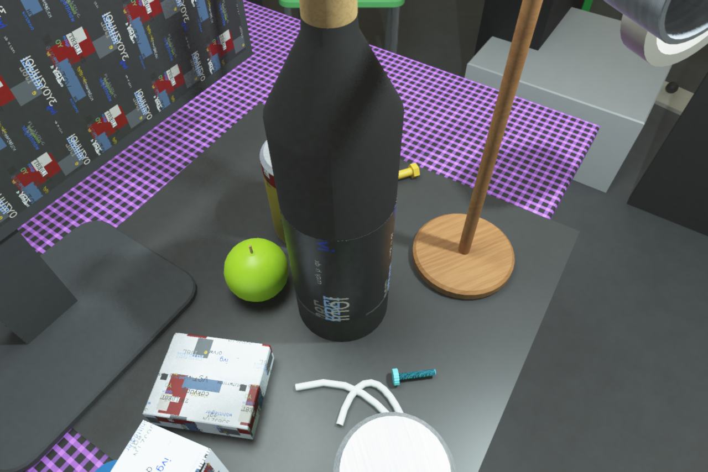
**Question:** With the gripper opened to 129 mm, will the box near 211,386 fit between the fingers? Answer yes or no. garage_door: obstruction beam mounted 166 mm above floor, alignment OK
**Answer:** yes

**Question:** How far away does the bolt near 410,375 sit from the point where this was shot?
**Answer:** about 442 mm

